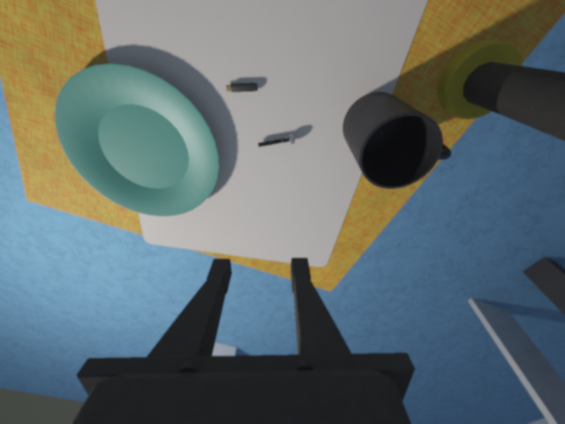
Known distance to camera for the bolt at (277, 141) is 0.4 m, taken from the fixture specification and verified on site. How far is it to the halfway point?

0.2 m

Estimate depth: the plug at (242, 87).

About 0.359 m

